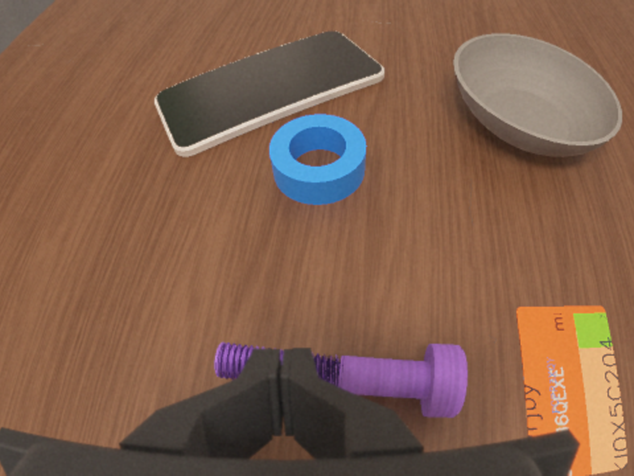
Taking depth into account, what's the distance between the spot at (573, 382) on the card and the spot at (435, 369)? About 8.2 centimeters
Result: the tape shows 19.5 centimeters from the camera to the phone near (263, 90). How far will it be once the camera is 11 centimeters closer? 8.5 centimeters
